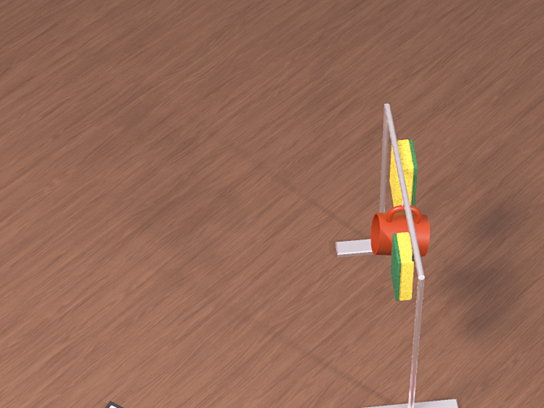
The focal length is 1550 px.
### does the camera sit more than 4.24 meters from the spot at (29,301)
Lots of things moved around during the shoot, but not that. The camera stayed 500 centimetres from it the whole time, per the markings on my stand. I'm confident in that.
Yes

